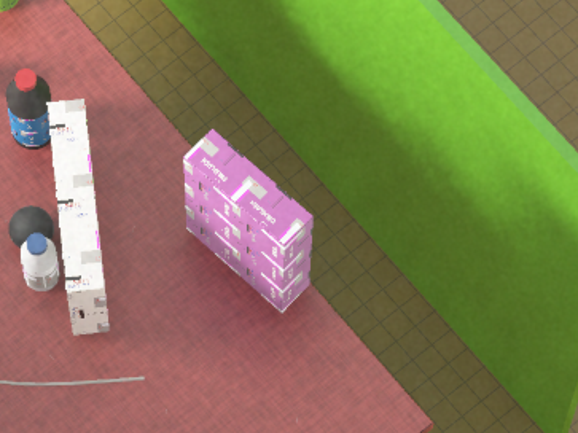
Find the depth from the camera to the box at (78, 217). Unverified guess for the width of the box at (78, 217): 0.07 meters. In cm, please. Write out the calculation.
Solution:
Actual size ≈ 5.4 cm
Edges: (59, 219), (96, 215)
Apparent size = √((96 - 59)² + (219 - 215)²) = 37 px
Focal length ≈ 3320 px
Distance from the camera = focal length · actual size / apparent size = 3320 · 5.4 / 37 = 484.5 cm
